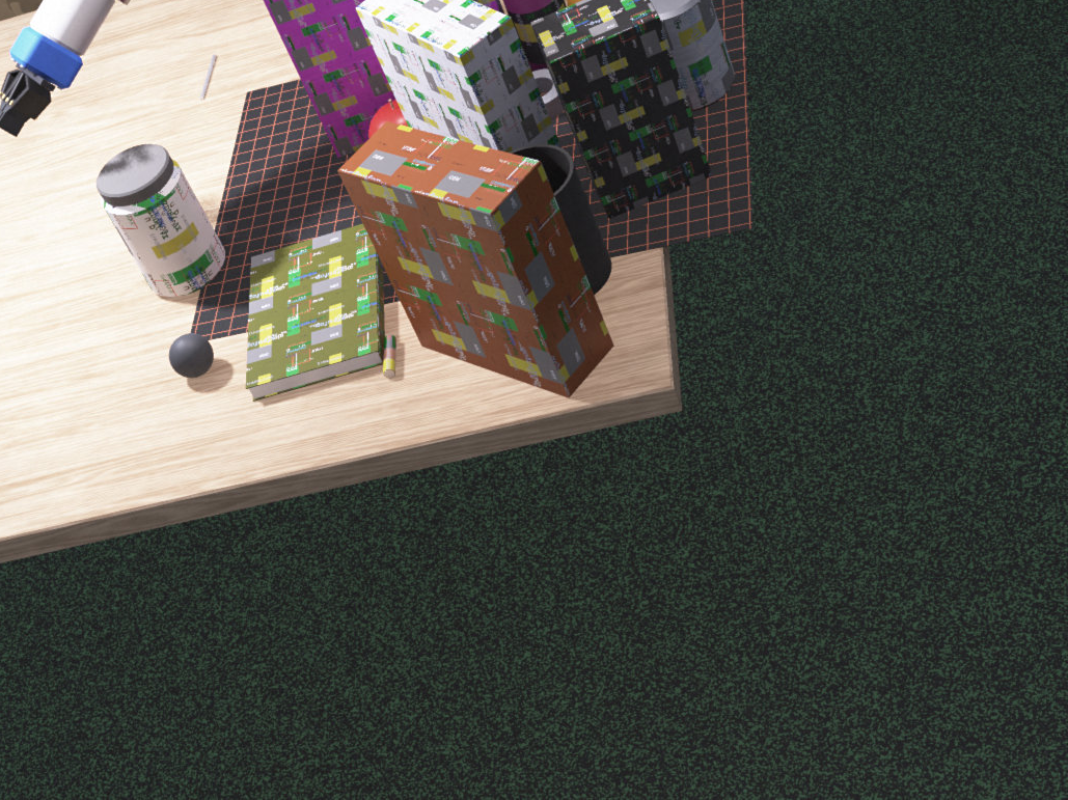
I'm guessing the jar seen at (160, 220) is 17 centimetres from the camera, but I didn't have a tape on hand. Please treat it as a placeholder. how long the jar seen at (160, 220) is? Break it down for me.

Distance ≈ 197.7 cm
Endpoints: (121, 151), (199, 288)
Span in pixels = √((199 − 121)² + (288 − 151)²) = 158 px
Focal length ≈ 2150 px
Real span = distance × span in pixels / focal length = 197.7 × 158 / 2150 = 14.5 cm
